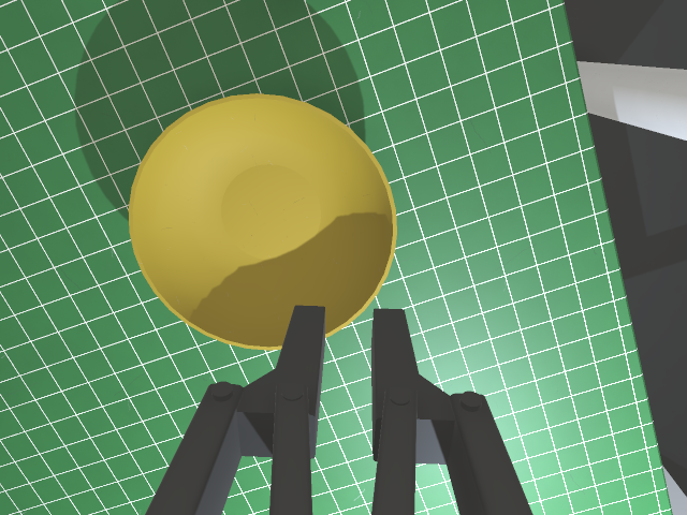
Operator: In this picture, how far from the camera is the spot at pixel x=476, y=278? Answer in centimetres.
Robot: Maybe 48.7 centimeters.
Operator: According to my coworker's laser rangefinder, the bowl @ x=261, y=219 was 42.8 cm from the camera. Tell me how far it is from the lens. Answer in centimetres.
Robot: It's 42.8 centimeters away.
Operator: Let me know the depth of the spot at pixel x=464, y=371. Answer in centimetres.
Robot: 47.7 centimeters.
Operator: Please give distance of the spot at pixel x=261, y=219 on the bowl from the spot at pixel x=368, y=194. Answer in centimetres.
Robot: Straight line: 8.4 centimeters.
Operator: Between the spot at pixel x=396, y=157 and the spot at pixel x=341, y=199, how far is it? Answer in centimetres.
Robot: 4.9 centimeters
